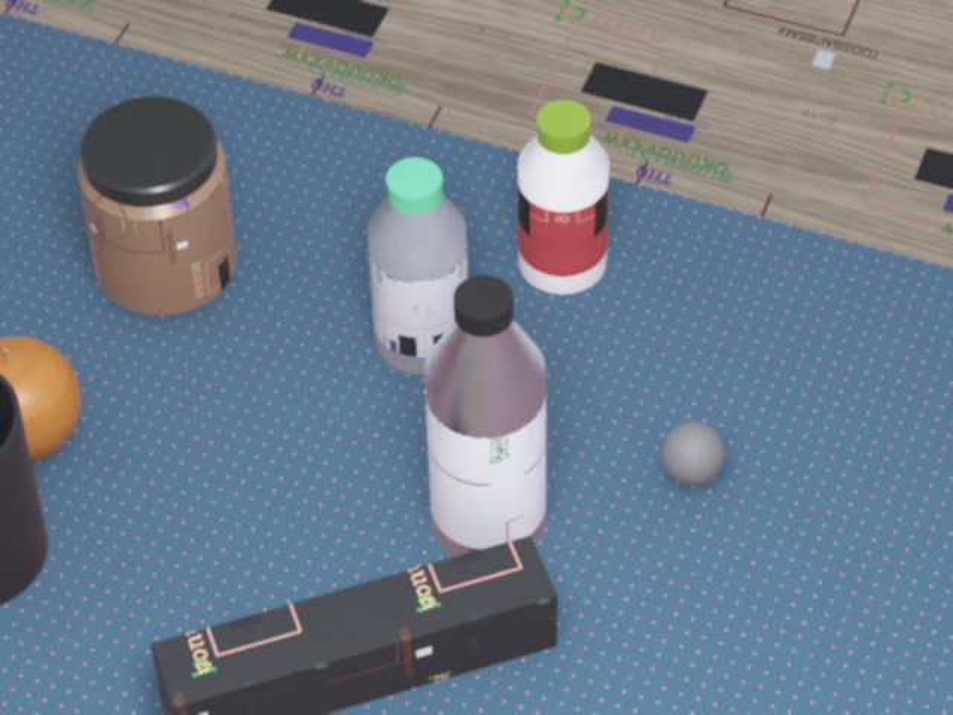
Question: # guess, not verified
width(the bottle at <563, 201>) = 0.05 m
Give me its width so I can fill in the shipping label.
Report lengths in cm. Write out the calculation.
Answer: Depth ≈ 165.6 cm
Opposite edges: (518, 196), (606, 196)
Size in the image = 606 − 518 = 88 px
Focal length ≈ 2930 px
Actual size = depth × size in the image / focal length = 165.6 × 88 / 2930 = 5.0 cm
